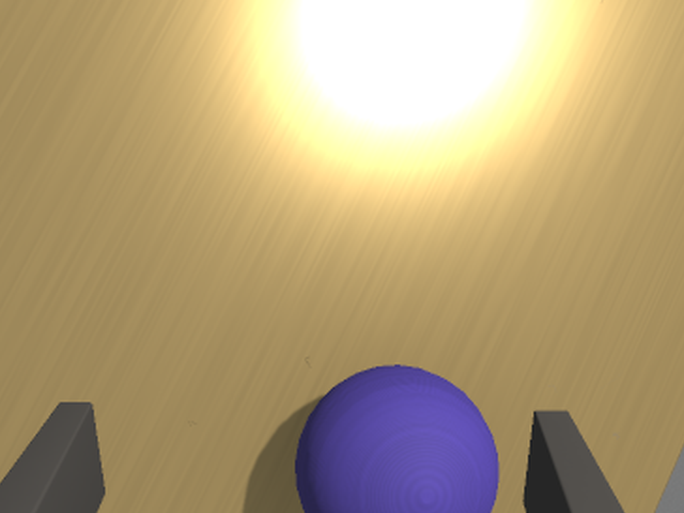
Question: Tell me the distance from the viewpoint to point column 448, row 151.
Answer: That's 22.6 cm.

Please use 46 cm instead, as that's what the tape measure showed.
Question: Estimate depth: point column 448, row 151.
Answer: Based on your figure, 46 cm.

